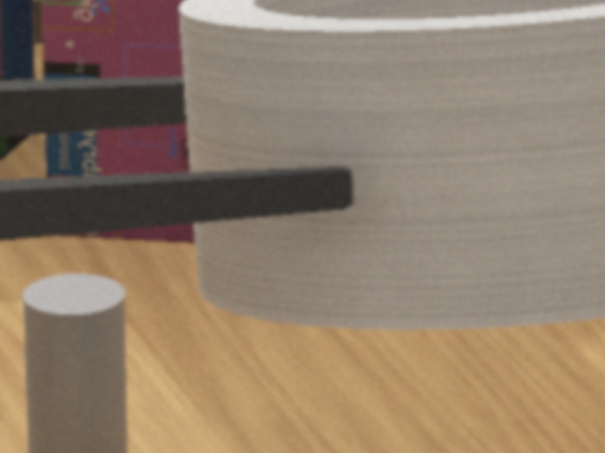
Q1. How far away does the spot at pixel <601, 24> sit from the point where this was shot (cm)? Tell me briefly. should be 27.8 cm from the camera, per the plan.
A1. The depth is 74.1 centimeters.

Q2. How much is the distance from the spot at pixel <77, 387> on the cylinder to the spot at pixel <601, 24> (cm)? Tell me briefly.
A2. Around 46.4 centimeters.

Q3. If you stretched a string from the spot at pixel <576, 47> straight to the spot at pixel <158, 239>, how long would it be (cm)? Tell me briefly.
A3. It's about 62 centimeters.

